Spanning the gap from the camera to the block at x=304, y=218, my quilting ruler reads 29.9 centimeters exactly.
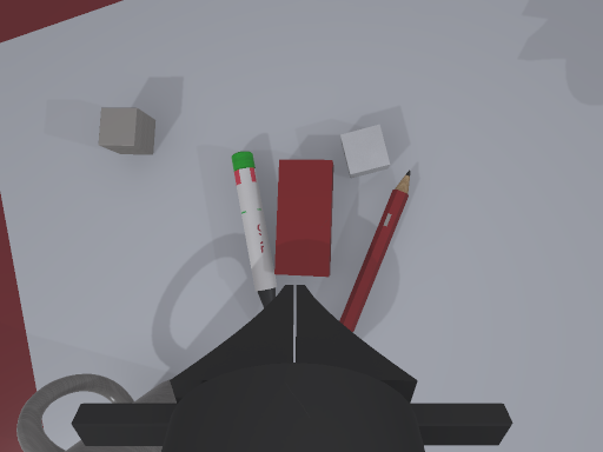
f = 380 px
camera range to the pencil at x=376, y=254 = 30 centimeters
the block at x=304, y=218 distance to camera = 29.9 centimeters
